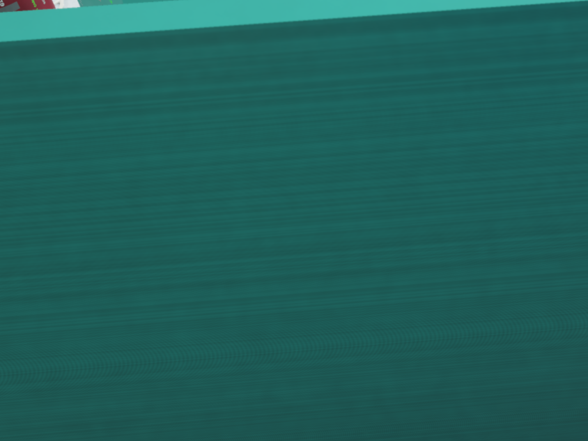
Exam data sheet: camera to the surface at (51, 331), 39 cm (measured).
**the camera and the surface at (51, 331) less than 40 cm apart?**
Yes

